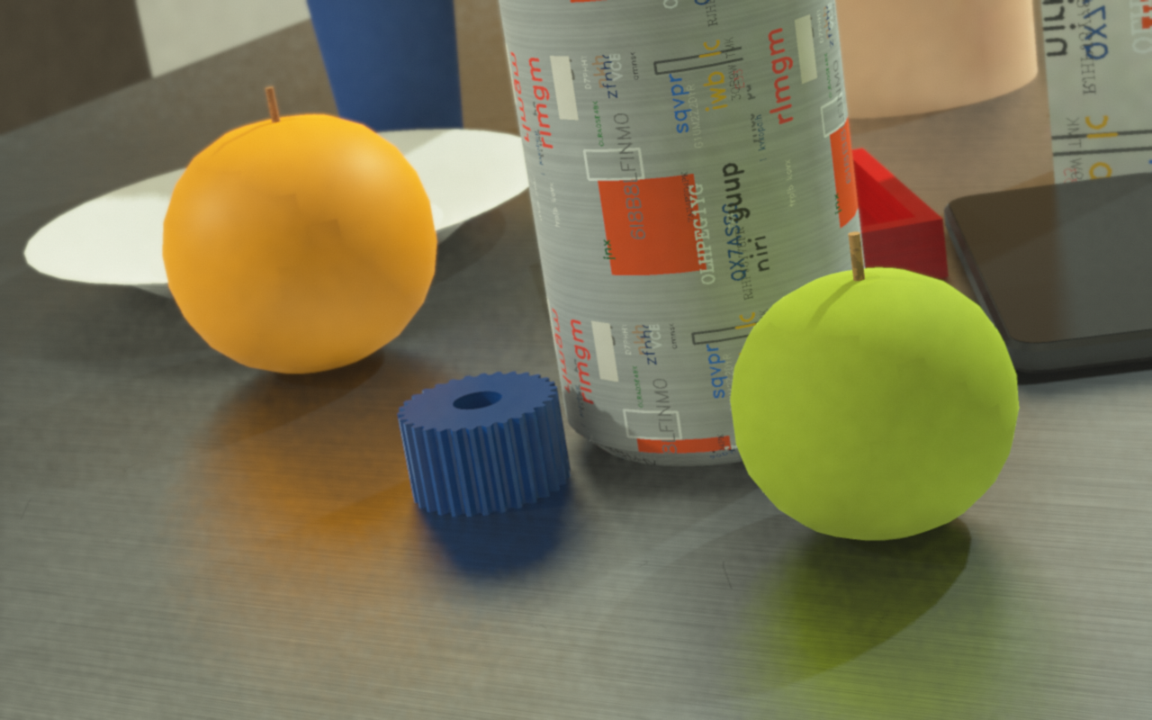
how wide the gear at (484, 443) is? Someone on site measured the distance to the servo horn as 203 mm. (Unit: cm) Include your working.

Depth ≈ 50.3 cm
Endpoints: (406, 457), (563, 431)
Apparent span = √((563 - 406)² + (457 - 431)²) = 159 px
Focal length ≈ 2080 px
Physical span = depth × apparent span / focal length = 50.3 × 159 / 2080 = 3.8 cm
